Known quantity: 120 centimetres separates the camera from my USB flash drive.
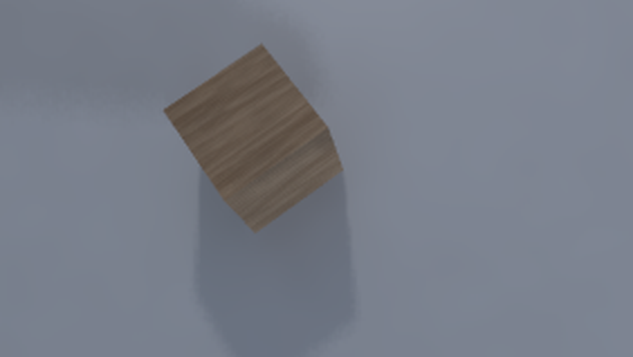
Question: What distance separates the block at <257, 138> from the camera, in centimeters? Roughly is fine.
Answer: 26 centimetres

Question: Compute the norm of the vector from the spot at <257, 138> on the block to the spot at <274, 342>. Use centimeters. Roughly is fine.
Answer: 9 centimetres

